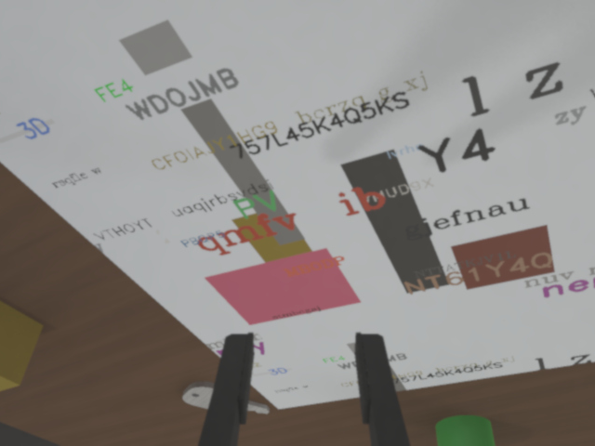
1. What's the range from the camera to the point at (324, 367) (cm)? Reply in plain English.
The point at (324, 367) is at a depth of 25.6 cm.
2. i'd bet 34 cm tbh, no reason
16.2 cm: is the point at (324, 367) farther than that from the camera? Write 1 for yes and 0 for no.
1
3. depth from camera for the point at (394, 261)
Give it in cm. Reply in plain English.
Relative to the camera, the point at (394, 261) sits at a depth of 19.4 cm.
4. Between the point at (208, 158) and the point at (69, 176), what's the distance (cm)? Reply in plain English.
From the point at (208, 158) to the point at (69, 176) it is 4.4 cm.
